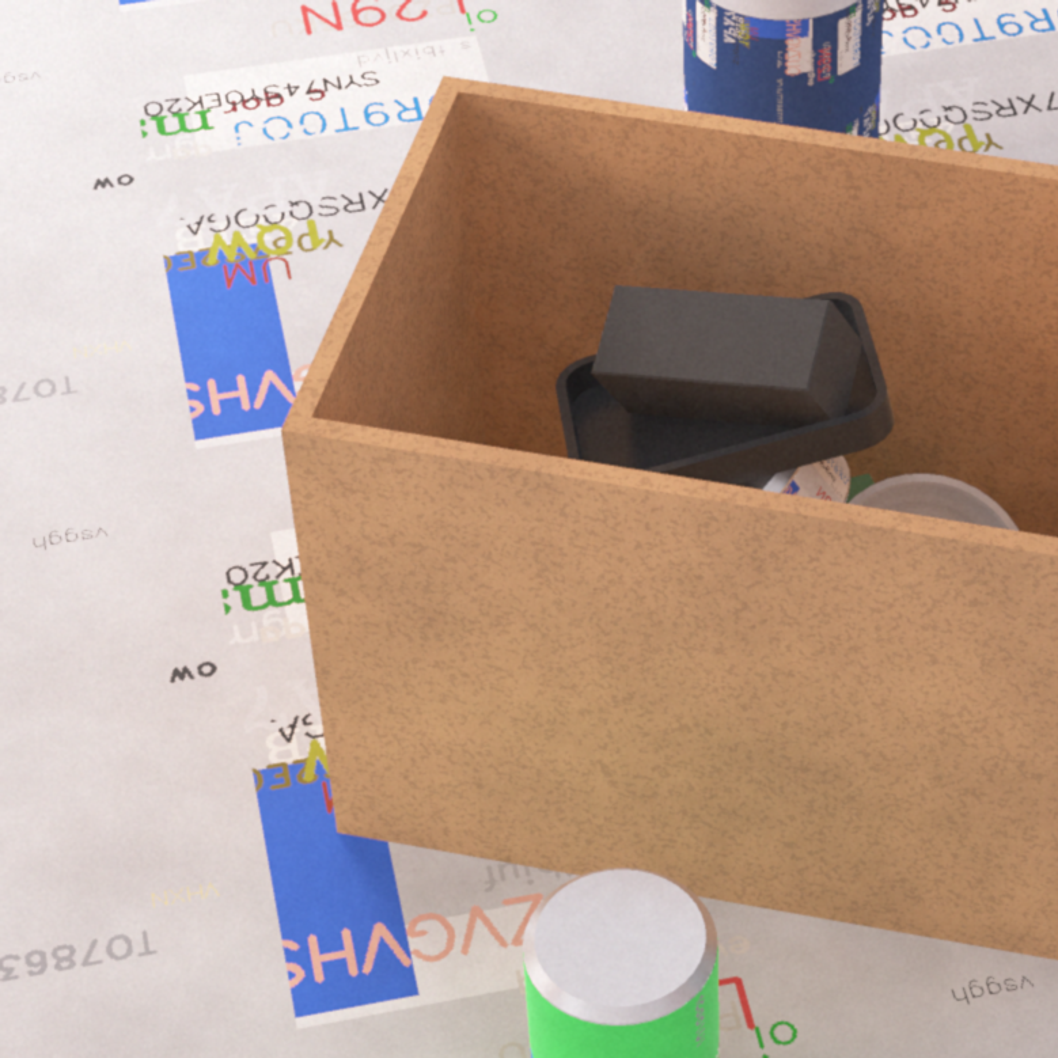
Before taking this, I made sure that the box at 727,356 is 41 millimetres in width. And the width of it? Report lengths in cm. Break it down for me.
Real span = 4.1 cm (as stated)
Answer: 4.1 cm
